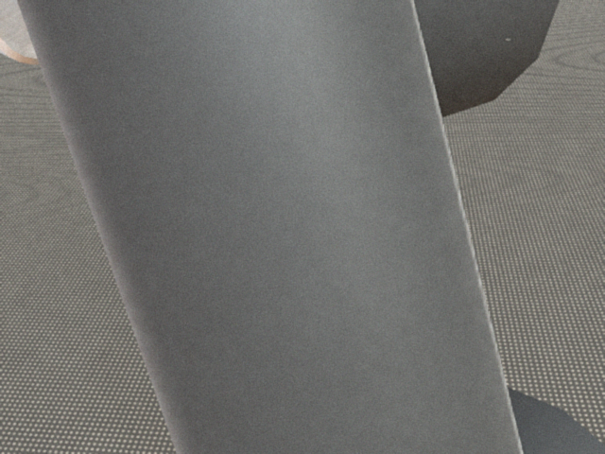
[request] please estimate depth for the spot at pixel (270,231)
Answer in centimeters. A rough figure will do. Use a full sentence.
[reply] The spot at pixel (270,231) has a depth from the camera of 11 centimetres.
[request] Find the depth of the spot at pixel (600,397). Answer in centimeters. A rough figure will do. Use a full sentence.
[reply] The spot at pixel (600,397) sits 125 centimetres from the camera.
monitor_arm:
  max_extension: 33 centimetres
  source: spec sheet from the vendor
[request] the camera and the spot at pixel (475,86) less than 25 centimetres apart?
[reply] yes
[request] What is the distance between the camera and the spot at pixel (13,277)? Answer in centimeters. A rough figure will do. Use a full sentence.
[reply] The camera is separated from the spot at pixel (13,277) by 167 centimetres.
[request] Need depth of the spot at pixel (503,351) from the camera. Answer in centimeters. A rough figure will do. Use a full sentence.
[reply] The spot at pixel (503,351) has a depth from the camera of 136 centimetres.
